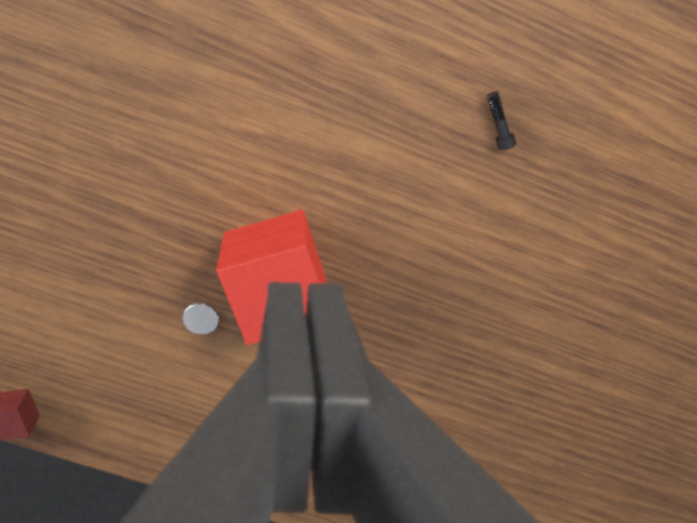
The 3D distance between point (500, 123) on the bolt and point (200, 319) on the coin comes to 20 centimeters.
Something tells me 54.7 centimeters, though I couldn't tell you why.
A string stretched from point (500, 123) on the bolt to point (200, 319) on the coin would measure 20 centimeters.
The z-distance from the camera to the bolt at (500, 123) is 31.5 centimeters.
